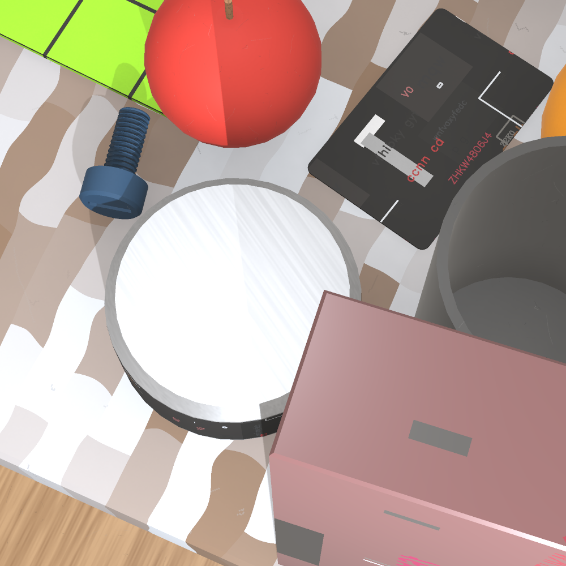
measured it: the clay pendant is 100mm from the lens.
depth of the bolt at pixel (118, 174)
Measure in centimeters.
Roughly 45.2 cm
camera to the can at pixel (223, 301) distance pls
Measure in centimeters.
Roughly 42.3 cm
